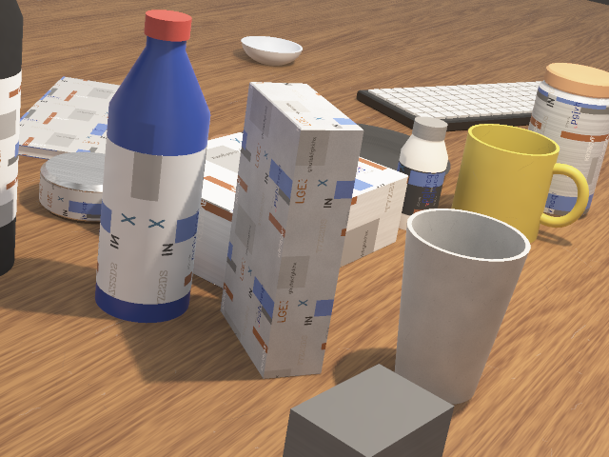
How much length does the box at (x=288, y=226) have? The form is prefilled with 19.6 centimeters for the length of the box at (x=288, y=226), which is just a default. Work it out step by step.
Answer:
Depth ≈ 68.0 cm
Edges: (271, 377), (309, 85)
Apparent span = √((309 − 271)² + (377 − 85)²) = 294 px
Focal length ≈ 1030 px
Actual span = depth × apparent span / focal length = 68.0 × 294 / 1030 = 19.4 cm
